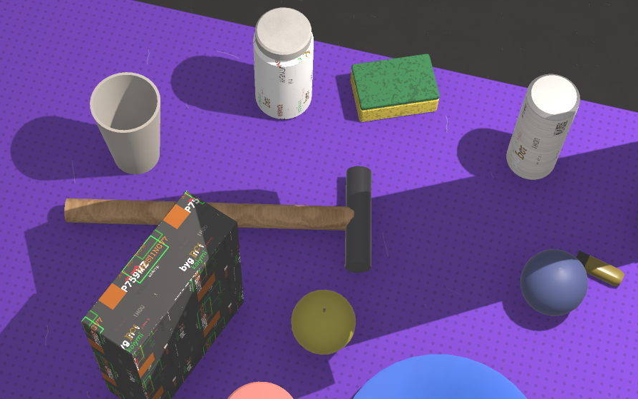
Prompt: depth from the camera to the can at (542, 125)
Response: 1.247m

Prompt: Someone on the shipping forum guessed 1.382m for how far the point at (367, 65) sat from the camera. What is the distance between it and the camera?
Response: 1.372m

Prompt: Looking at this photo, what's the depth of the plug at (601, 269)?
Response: 1.289m

